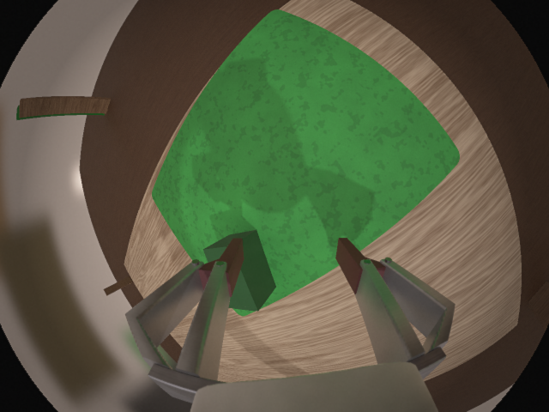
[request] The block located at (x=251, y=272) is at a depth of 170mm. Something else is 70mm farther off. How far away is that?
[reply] 240mm
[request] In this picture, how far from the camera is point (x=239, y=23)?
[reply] 778mm
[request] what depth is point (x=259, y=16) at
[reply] 721mm
